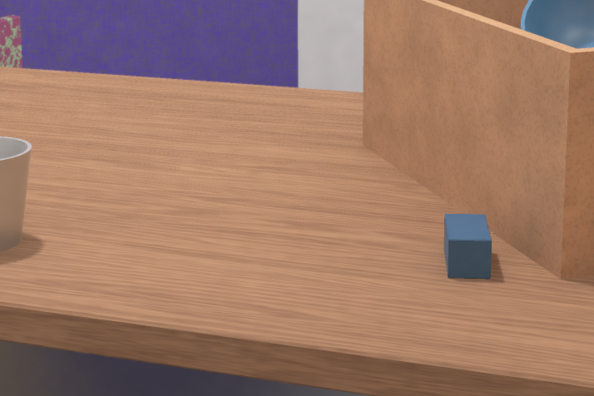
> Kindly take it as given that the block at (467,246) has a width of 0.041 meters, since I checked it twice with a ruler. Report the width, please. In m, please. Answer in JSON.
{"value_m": 0.041}
